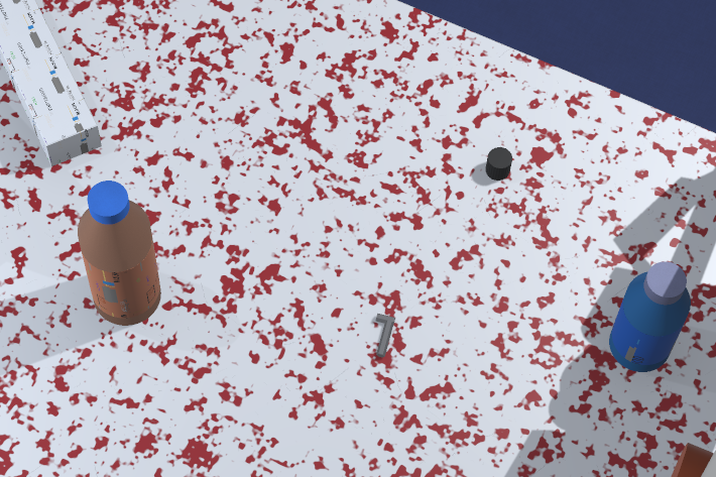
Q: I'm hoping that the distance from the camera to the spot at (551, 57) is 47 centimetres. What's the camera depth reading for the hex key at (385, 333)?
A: approximately 147 centimetres
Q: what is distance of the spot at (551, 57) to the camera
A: approximately 254 centimetres
